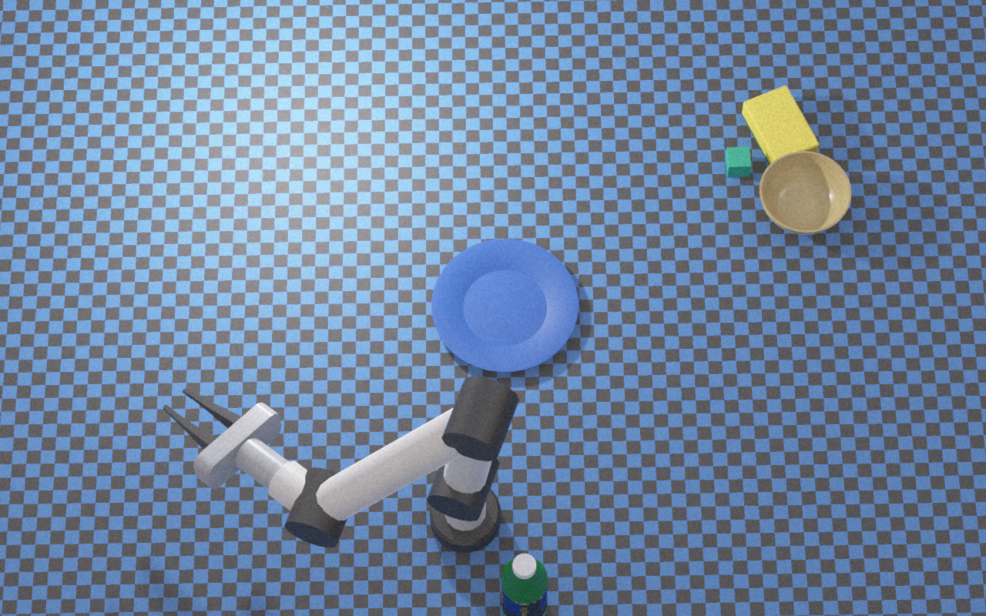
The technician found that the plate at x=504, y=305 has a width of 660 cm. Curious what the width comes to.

It looks closer to 21 cm, so I'd double-check that 660 cm.

